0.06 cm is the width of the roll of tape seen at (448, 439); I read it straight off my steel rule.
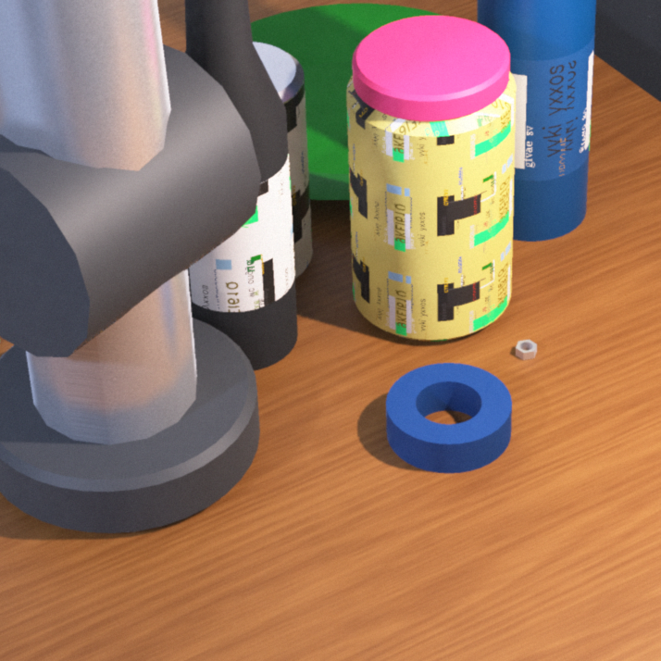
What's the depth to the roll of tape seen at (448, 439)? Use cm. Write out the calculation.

0.06 cm can't be right, so I'll go by the picture.
Physical size ~ 6.0 cm
Opposite edges: (386, 418), (511, 418)
Size in pixels = 511 - 386 = 125 px
Focal length ~ 2330 px
Depth = focal length * physical size / size in pixels = 2330 * 6.0 / 125 = 111.8 cm
